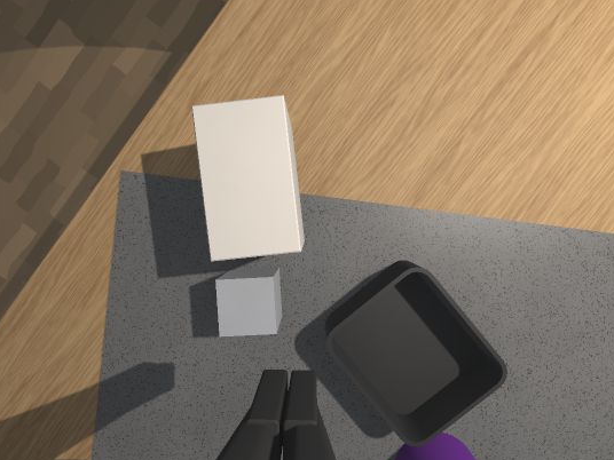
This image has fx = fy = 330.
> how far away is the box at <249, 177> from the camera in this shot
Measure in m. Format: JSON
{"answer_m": 0.182}
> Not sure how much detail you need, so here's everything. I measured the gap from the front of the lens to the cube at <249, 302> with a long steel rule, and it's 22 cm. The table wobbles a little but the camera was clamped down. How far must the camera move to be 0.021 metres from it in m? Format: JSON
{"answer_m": 0.199}
